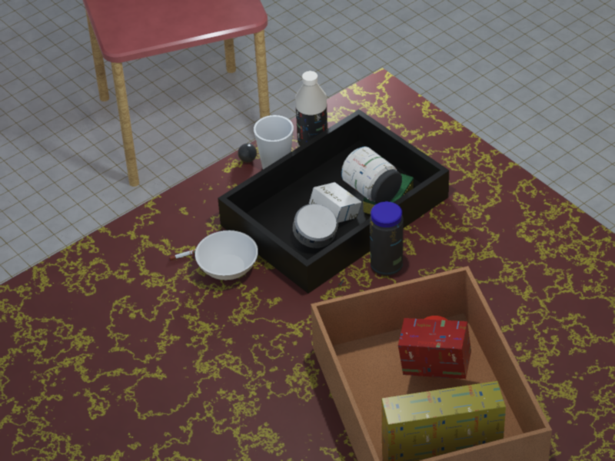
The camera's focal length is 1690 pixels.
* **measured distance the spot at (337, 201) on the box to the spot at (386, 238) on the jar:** 19 centimetres
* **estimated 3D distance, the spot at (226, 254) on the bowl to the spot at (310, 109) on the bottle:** 35 centimetres
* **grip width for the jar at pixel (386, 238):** 6 centimetres
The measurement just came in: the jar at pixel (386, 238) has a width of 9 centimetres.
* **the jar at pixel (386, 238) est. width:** 9 centimetres
